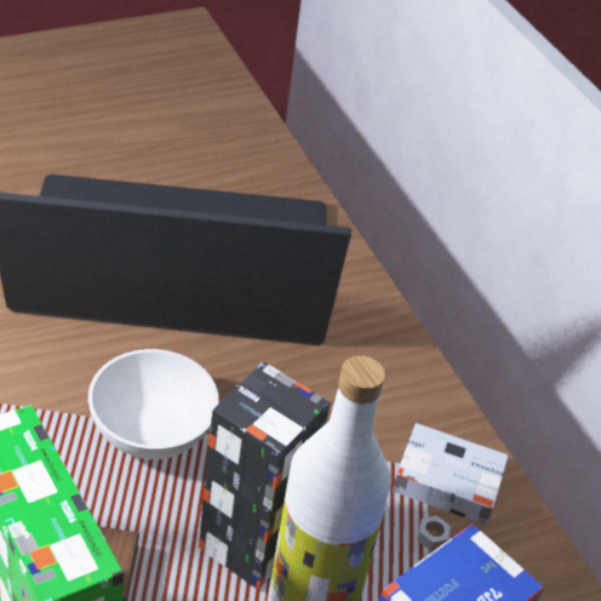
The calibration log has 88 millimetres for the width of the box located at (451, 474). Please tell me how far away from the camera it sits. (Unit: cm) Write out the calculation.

Actual size ≈ 8.8 cm (your figure)
Opposite edges: (404, 457), (497, 490)
Size in pixels = √((497 − 404)² + (490 − 457)²) = 99 px
Focal length ≈ 1220 px
Depth = focal length × actual size / size in pixels = 1220 × 8.8 / 99 = 108.4 cm
